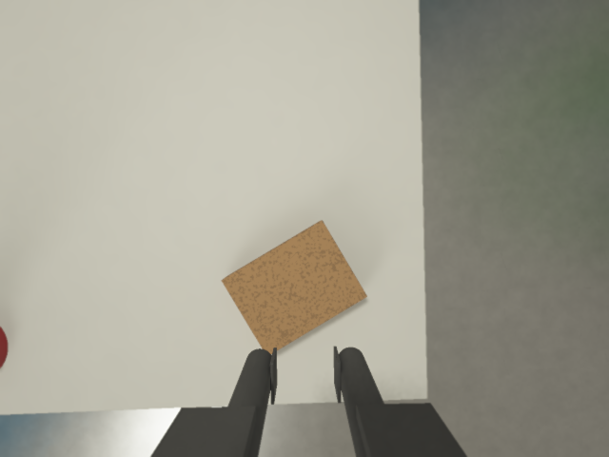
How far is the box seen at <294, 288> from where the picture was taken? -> 46 cm.
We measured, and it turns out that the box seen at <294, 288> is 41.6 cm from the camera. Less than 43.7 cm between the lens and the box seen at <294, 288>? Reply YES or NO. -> YES.
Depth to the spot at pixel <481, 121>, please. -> 118 cm.
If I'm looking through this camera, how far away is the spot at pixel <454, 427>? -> 119 cm.
